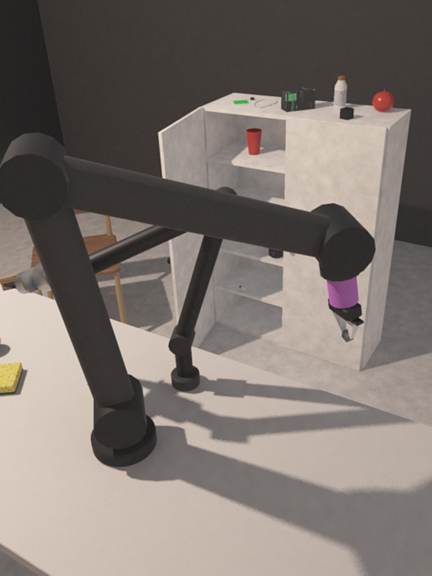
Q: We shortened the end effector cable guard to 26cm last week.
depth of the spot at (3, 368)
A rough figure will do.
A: 147cm
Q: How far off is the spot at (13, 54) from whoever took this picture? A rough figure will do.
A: 453cm
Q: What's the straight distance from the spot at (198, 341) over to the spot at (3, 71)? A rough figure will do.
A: 299cm
